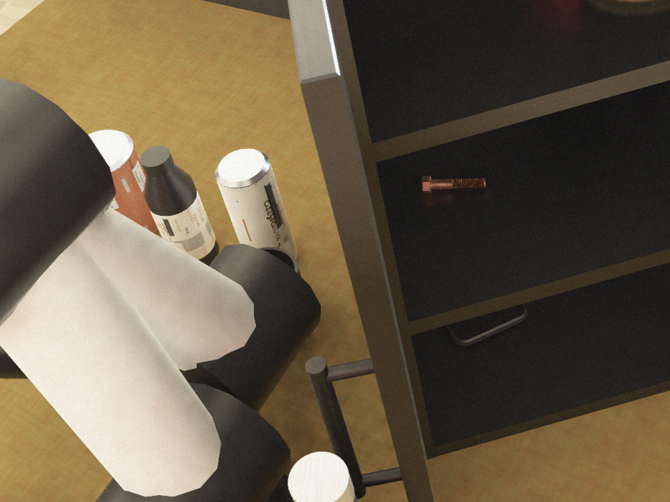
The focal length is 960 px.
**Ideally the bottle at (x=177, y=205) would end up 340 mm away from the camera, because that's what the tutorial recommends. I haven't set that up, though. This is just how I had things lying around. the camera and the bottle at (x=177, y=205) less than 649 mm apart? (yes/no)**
no

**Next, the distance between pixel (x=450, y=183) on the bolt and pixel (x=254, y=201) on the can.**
approximately 222 mm

